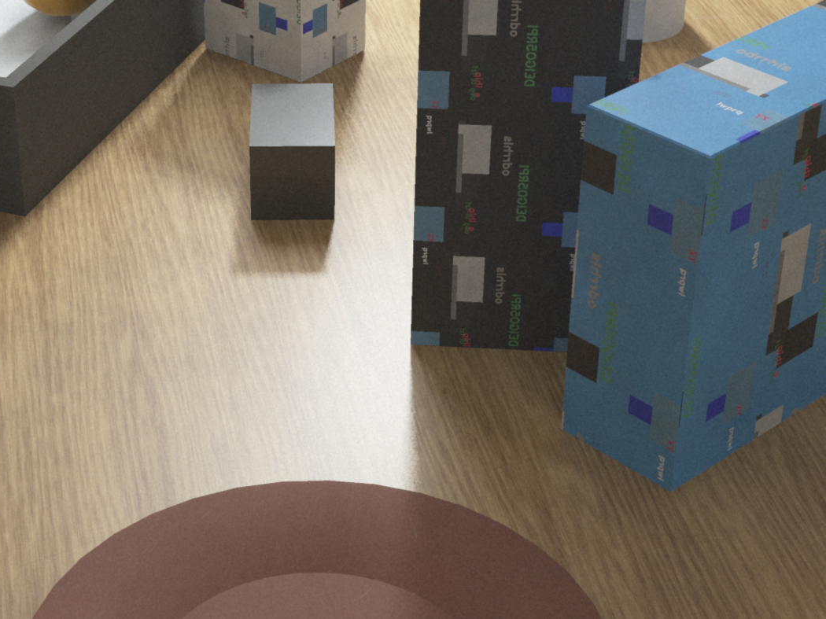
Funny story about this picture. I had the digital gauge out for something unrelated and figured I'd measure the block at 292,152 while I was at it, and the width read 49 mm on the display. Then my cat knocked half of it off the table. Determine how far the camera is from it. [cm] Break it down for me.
True span: about 4.9 cm (your figure)
Opposite edges: (249, 151), (334, 151)
Span in pixels = 334 - 249 = 85 px
Focal length: about 1940 px
Depth = focal length * true span / span in pixels = 1940 * 4.9 / 85 = 111.8 cm
